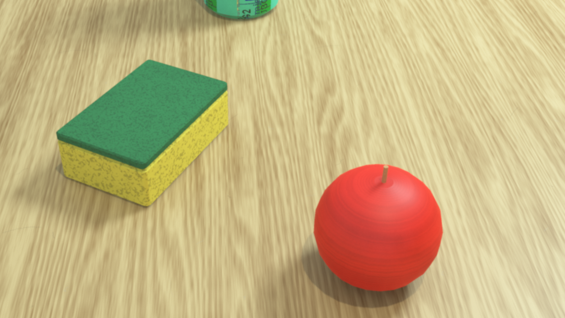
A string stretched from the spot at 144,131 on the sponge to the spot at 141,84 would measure 0.06 m.
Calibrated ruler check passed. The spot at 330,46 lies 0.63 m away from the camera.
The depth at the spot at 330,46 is 0.63 m.
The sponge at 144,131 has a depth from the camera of 0.47 m.
